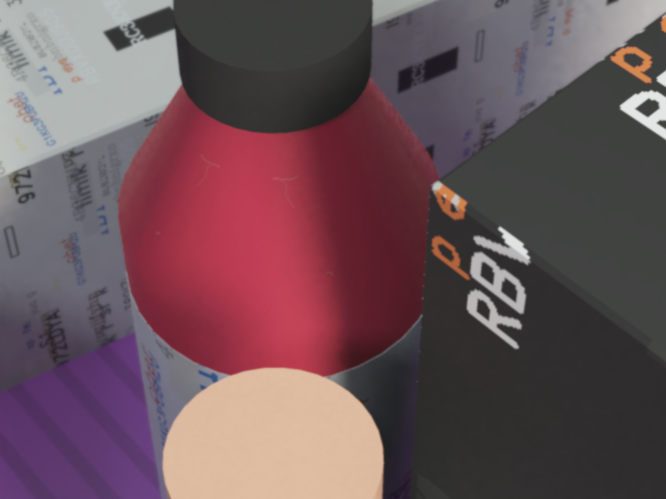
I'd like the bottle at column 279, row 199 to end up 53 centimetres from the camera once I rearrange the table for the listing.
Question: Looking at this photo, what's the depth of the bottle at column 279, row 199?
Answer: 25.9 centimetres.

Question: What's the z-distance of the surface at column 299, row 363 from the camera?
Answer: 27.5 centimetres.

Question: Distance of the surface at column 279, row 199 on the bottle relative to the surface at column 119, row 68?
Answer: 10.7 centimetres.

